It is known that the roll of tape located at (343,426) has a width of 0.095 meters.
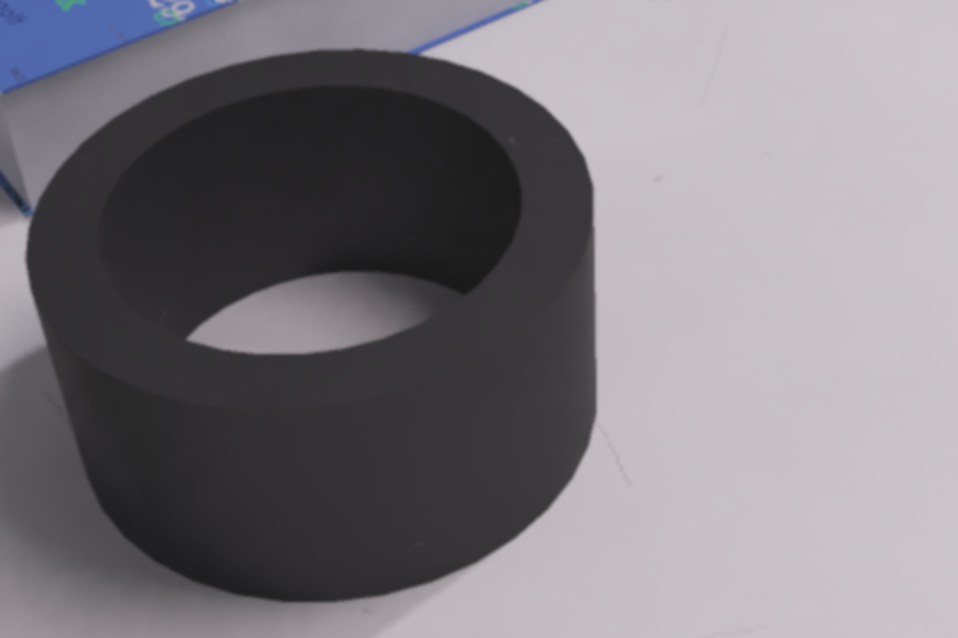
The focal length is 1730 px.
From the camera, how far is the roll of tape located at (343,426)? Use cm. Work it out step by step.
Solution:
Real size ~ 9.5 cm, as given
Edge pixels: (42, 329), (595, 321)
Size in pixels = sqrt((595 - 42)**2 + (329 - 321)**2) = 553 px
Distance = focal length * real size / size in pixels = 1730 * 9.5 / 553 = 29.7 cm
